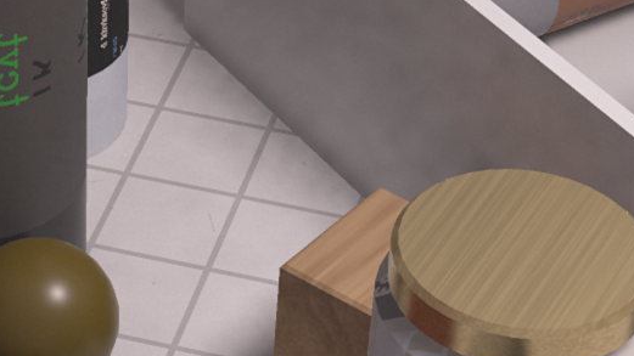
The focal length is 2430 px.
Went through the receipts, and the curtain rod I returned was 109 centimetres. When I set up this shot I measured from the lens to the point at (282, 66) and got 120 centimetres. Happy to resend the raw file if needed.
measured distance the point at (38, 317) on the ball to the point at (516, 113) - 22 centimetres
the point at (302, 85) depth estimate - 119 centimetres
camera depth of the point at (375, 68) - 113 centimetres
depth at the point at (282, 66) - 120 centimetres
